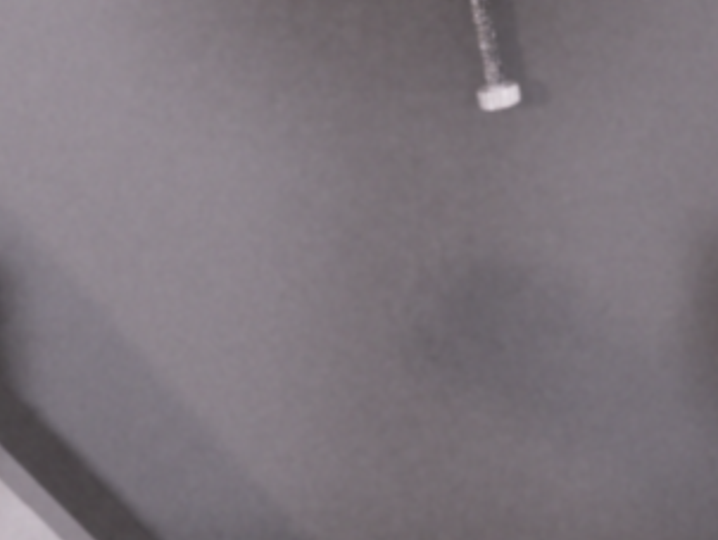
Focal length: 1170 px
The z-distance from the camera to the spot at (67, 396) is 20 centimeters.
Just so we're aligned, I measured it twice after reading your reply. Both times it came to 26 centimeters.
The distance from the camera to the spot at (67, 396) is 26 centimeters.
